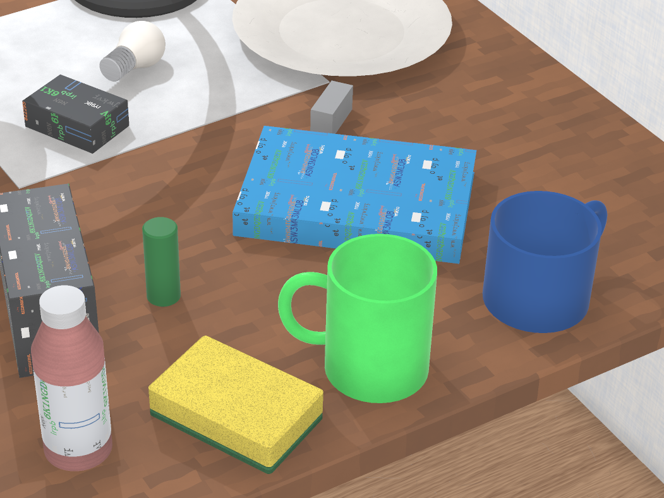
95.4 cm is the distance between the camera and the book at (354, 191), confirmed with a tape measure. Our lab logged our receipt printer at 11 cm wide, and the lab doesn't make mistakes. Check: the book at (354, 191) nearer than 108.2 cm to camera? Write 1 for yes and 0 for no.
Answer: 1
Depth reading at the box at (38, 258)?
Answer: 83.3 cm.
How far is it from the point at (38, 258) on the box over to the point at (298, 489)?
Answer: 18.8 cm.
